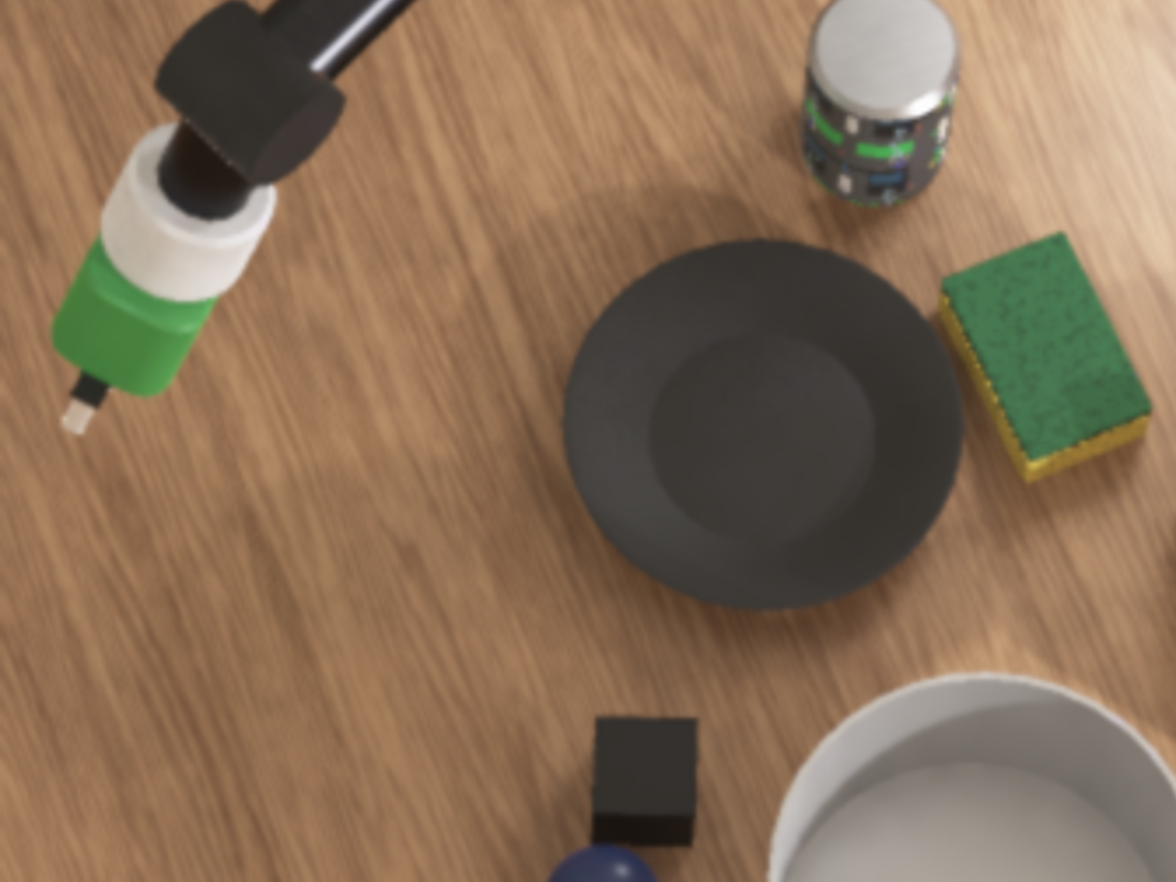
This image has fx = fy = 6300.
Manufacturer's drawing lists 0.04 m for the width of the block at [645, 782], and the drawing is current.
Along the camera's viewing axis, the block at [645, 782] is 2.49 m out.
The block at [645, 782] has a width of 0.04 m.
